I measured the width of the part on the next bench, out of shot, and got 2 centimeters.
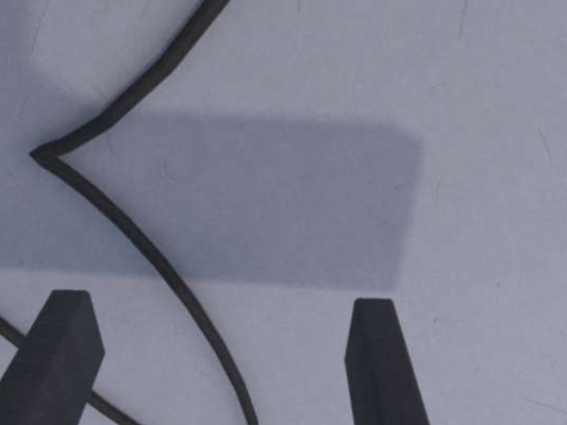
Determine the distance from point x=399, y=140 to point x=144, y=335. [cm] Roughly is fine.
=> 10 centimeters.
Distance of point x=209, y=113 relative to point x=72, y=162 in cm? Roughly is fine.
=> 4 centimeters.
